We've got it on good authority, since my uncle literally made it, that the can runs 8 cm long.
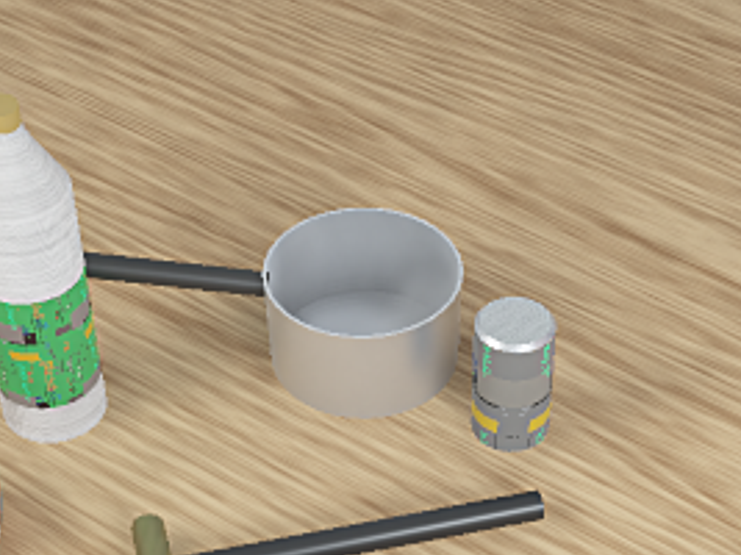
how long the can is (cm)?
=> 8 cm
